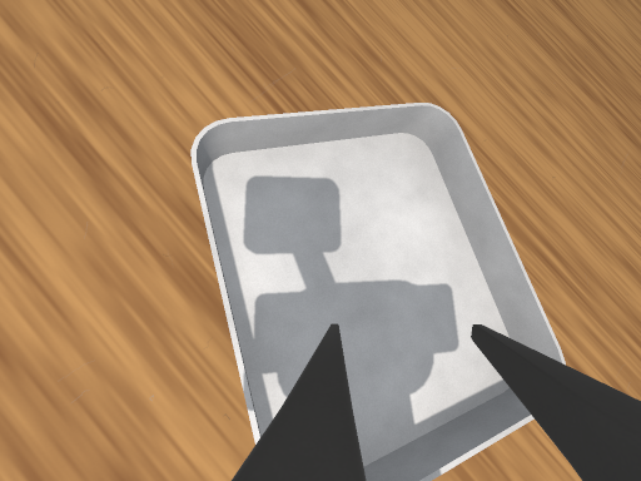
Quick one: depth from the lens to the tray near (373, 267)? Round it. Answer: 17 cm.
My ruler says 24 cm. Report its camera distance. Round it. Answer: 24 cm.
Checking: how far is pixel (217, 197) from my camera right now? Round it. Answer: 22 cm.
